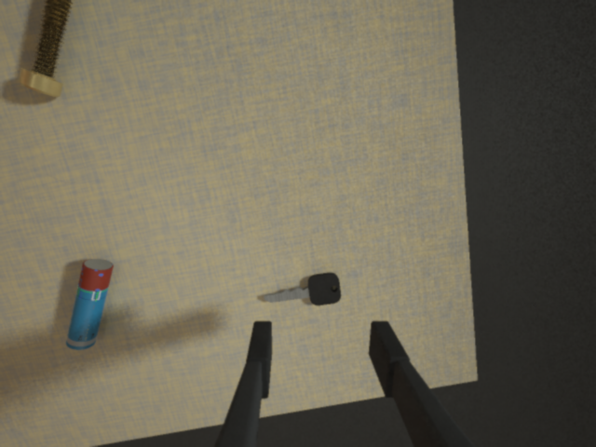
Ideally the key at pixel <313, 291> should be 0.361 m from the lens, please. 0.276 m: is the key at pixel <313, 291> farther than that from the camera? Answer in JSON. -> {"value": false}
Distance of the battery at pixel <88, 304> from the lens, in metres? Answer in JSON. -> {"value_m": 0.162}
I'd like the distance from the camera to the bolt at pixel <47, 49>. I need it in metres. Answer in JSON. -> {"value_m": 0.139}
